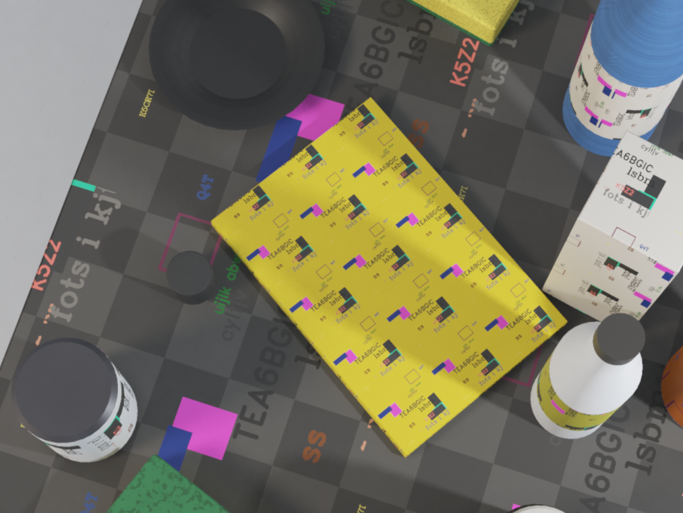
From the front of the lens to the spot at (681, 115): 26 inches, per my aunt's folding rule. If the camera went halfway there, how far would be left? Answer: 13 inches
